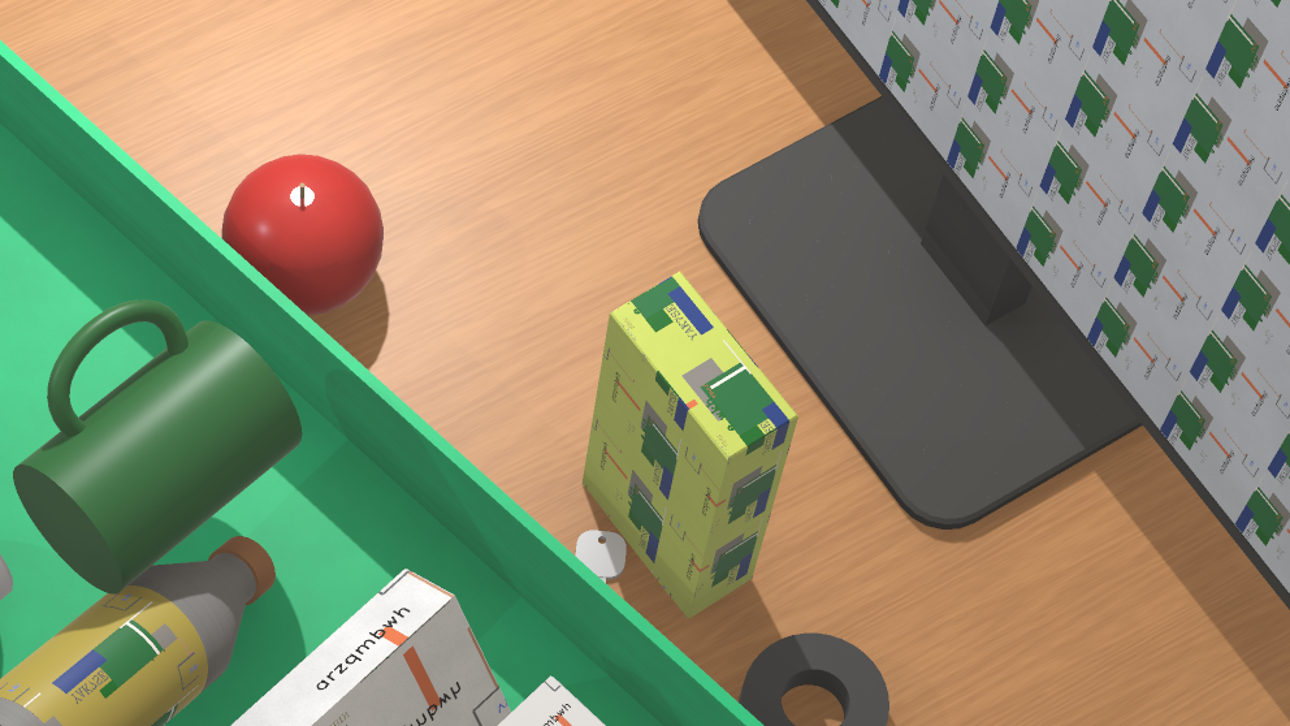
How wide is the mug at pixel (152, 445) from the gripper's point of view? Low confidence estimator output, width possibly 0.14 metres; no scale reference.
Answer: 0.12 metres
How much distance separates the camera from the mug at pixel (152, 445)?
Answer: 1.42 metres
